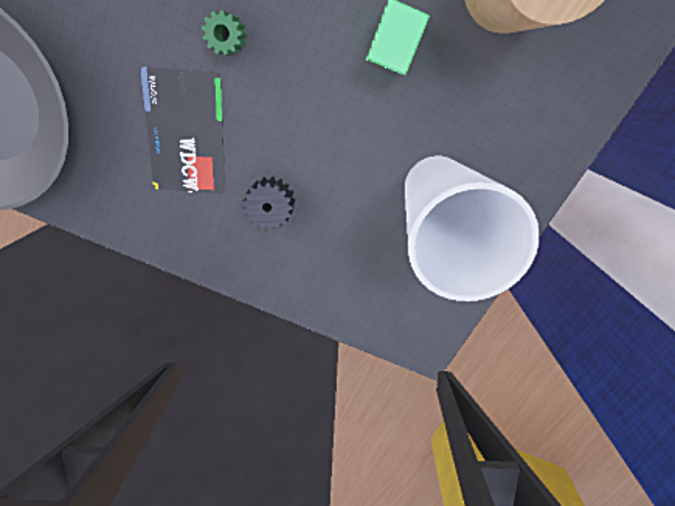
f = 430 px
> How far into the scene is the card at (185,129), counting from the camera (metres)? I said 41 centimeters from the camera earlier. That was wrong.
0.306
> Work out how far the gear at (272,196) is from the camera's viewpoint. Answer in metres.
0.304
